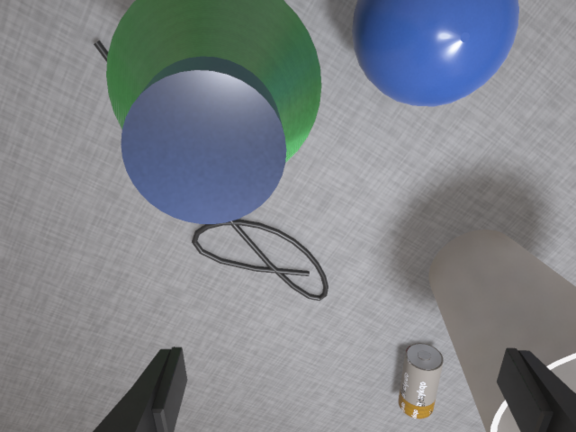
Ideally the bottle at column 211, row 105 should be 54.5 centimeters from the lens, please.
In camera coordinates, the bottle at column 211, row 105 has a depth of 8 centimeters.
